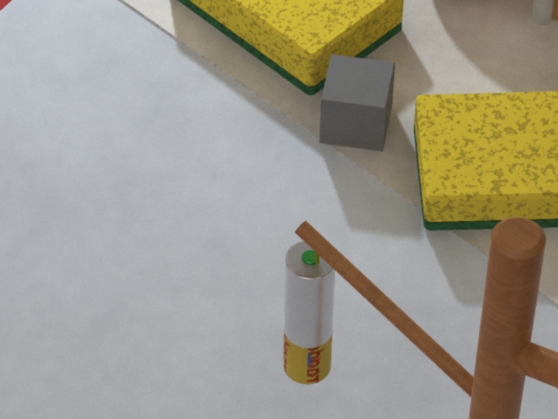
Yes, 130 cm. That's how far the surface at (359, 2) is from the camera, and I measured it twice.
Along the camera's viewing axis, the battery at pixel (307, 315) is 89 cm out.
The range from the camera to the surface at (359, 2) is 130 cm.
